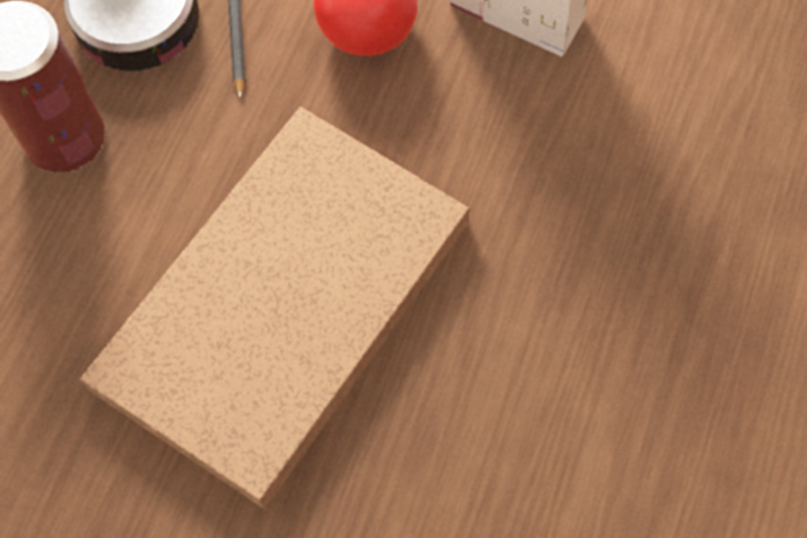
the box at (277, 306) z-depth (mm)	872
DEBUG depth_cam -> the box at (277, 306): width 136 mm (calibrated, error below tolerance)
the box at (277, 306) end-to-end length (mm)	221
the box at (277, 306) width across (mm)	136
